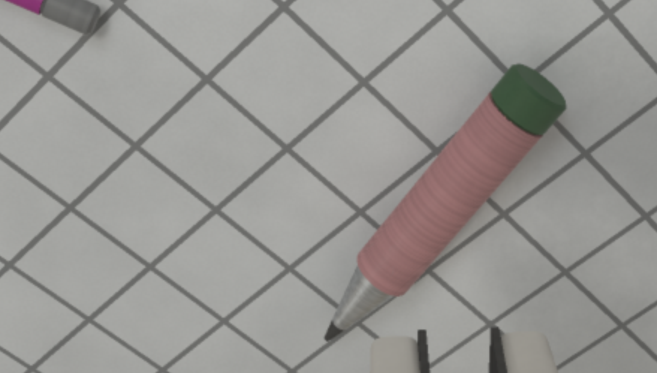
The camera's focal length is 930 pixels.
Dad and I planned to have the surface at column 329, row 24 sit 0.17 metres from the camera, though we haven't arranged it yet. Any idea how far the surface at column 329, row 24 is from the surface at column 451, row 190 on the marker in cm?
The segment joining the surface at column 451, row 190 on the marker and the surface at column 329, row 24 has a length of 5.7 centimetres.

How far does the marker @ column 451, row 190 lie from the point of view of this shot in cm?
The z-distance from the camera to the marker @ column 451, row 190 is 25.7 centimetres.

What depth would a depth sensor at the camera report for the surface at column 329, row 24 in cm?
In camera coordinates, the surface at column 329, row 24 has a depth of 25.1 centimetres.

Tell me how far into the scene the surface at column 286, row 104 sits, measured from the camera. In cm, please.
In camera coordinates, the surface at column 286, row 104 has a depth of 26.4 centimetres.

